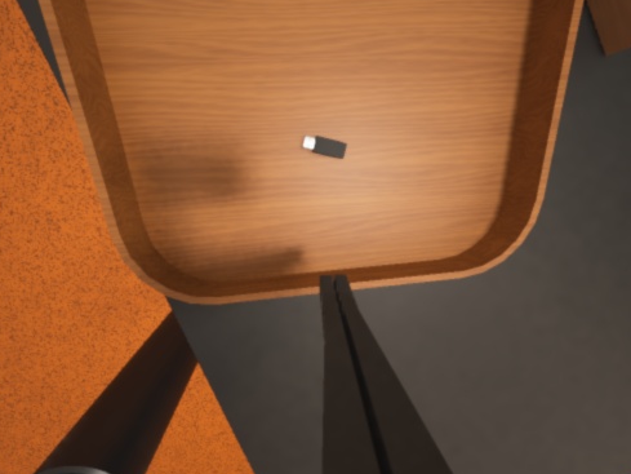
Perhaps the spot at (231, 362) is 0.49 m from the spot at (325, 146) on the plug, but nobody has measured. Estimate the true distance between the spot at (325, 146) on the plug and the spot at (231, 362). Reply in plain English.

As the crow flies, the spot at (325, 146) on the plug to the spot at (231, 362) is 0.198 m.

